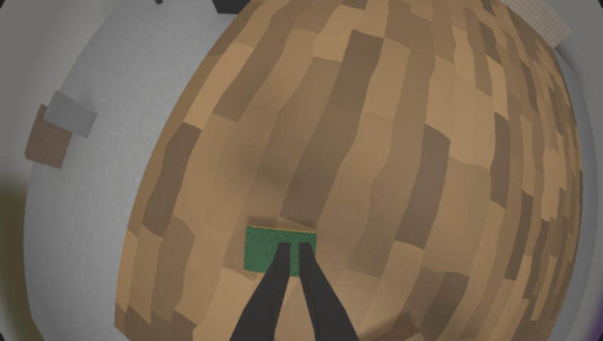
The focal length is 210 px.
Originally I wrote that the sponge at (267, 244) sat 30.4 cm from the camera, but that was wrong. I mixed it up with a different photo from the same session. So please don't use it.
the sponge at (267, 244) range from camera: 23.9 cm
